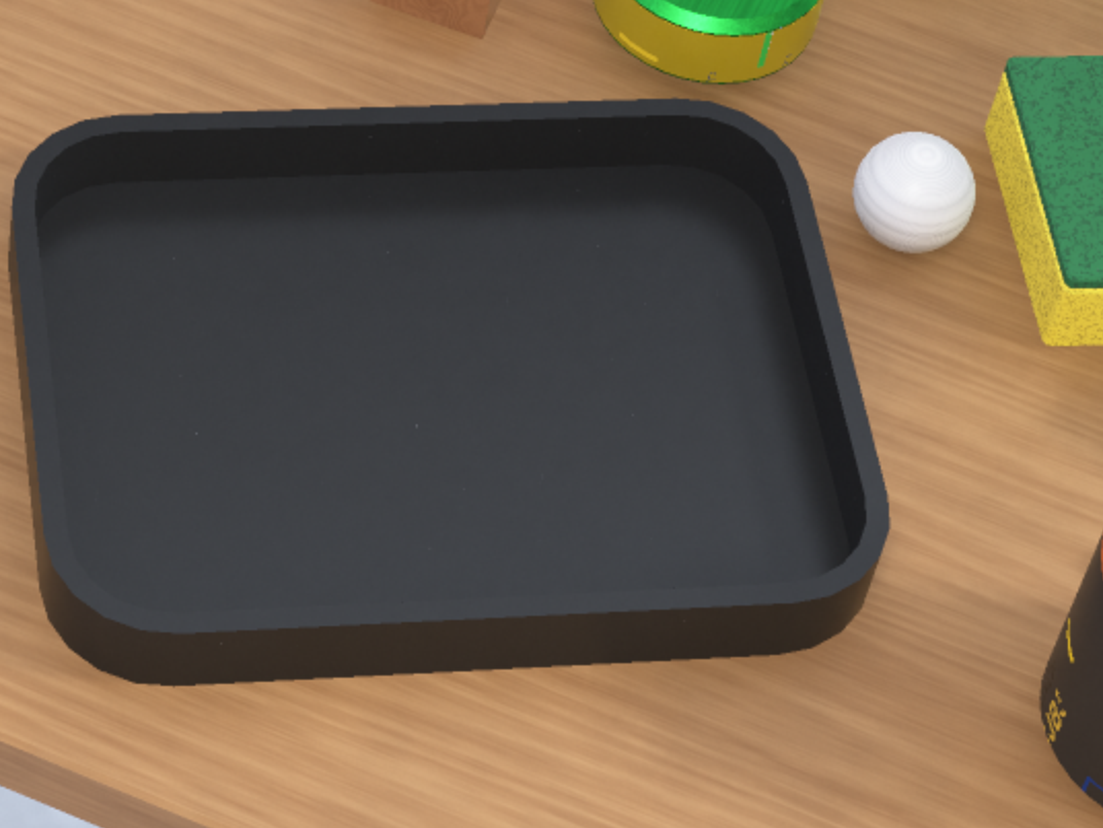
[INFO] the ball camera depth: 1.43 metres
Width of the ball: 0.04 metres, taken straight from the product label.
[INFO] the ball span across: 0.04 metres
